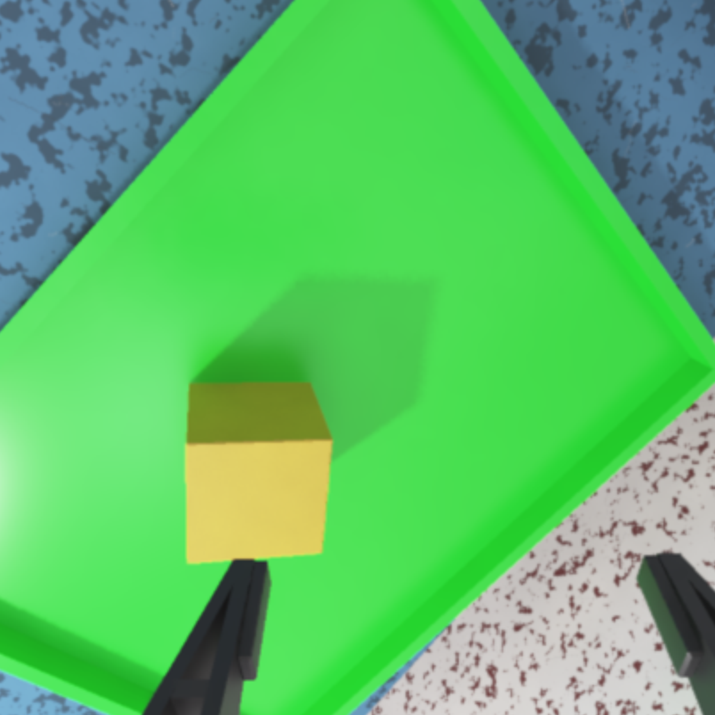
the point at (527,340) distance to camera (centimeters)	24
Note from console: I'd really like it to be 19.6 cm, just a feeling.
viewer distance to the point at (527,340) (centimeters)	24
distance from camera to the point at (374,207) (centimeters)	20.6
